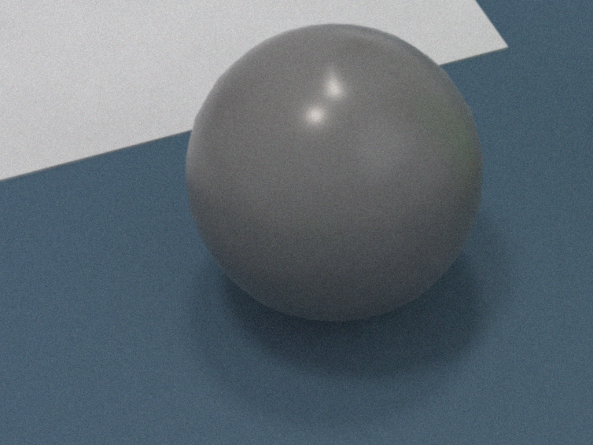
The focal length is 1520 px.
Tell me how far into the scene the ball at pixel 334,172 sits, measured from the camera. Around 26.2 cm
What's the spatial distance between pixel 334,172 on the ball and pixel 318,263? Around 1.7 cm
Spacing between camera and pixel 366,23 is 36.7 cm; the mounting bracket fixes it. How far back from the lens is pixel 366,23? 36.7 cm
